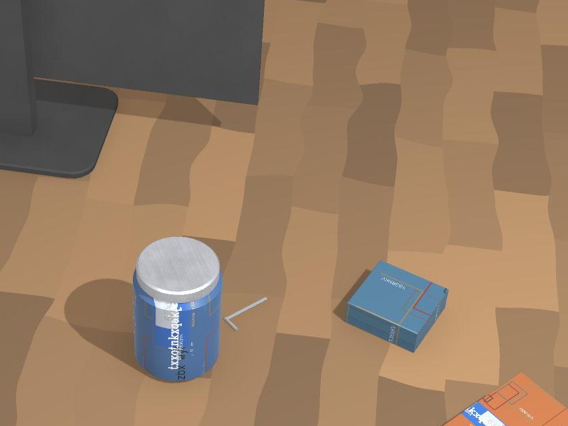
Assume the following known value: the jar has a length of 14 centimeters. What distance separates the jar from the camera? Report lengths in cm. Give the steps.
Physical size ≈ 14.0 cm (as stated)
Opposite edges: (177, 237), (177, 380)
Size in the image = 380 − 237 = 143 px
Focal length ≈ 1290 px
Depth = focal length × physical size / size in the image = 1290 × 14.0 / 143 = 126.3 cm
